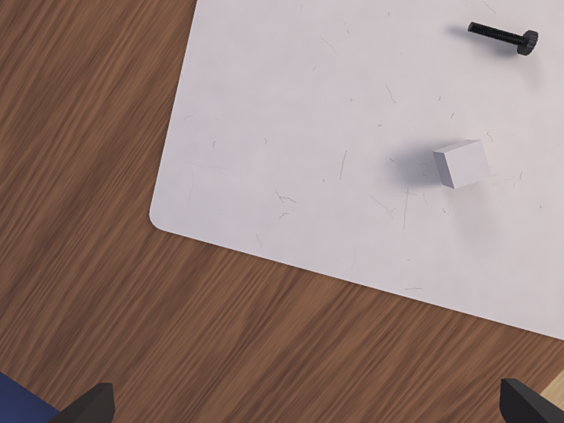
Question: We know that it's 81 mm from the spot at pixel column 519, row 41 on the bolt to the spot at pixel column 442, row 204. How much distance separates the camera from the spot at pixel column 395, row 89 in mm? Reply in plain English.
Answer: The range from the camera to the spot at pixel column 395, row 89 is 215 mm.

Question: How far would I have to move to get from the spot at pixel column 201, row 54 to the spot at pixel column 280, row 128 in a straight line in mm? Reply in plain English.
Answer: Measured in 3D, the distance from the spot at pixel column 201, row 54 to the spot at pixel column 280, row 128 is 51 mm.

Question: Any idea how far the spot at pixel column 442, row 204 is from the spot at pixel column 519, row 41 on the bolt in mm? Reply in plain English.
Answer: The Euclidean distance from the spot at pixel column 519, row 41 on the bolt to the spot at pixel column 442, row 204 measures 81 mm.

